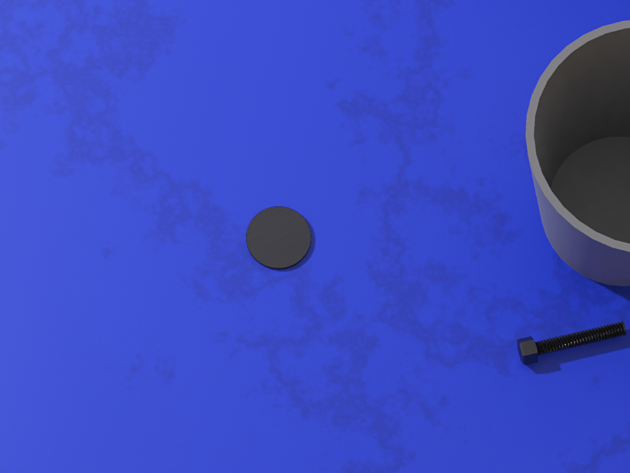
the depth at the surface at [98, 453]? Close to 1007 millimeters.
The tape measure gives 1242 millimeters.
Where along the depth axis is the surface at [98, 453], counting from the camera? 1242 millimeters.
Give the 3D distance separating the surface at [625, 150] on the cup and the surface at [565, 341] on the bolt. 103 millimeters
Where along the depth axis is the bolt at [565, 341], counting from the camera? 1253 millimeters.
